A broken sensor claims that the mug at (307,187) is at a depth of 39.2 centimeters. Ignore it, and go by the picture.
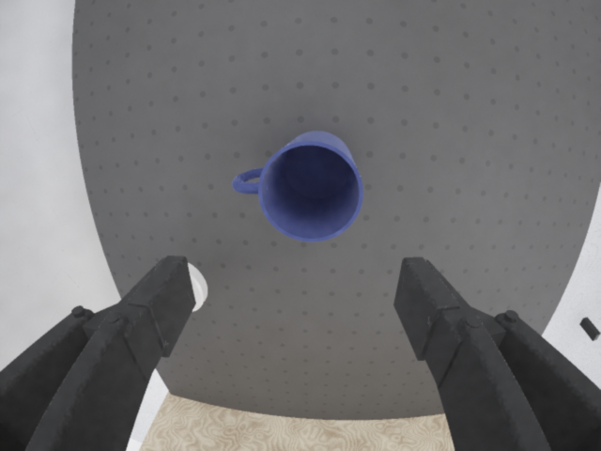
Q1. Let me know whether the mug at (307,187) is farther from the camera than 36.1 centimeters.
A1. no

